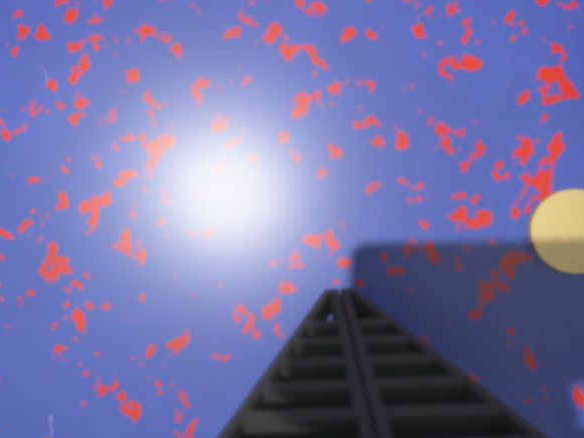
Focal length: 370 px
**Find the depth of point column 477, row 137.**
10.5cm

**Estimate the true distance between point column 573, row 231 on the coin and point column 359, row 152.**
6.1cm

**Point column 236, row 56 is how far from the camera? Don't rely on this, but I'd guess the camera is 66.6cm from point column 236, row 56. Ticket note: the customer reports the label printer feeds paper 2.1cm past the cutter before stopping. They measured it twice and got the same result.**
11.4cm

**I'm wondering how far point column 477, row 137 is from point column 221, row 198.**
7.6cm

